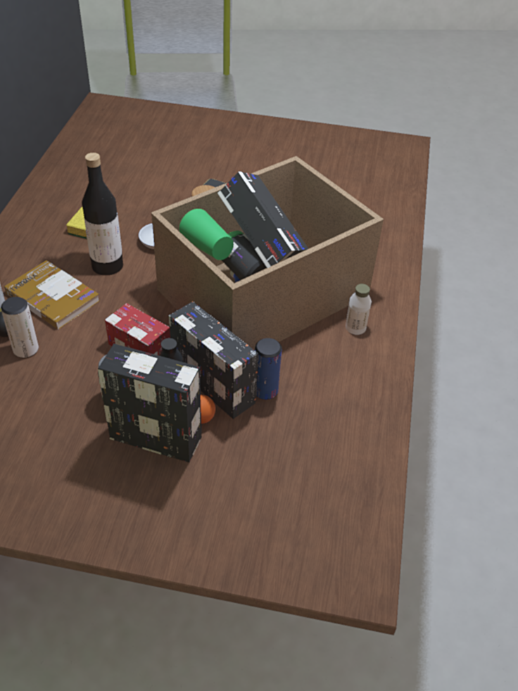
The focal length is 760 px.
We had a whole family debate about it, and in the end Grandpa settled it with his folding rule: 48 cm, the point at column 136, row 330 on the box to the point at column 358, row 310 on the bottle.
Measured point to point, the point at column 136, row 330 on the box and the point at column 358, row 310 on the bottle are 48 cm apart.
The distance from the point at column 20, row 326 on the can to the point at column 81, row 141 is 87 cm.
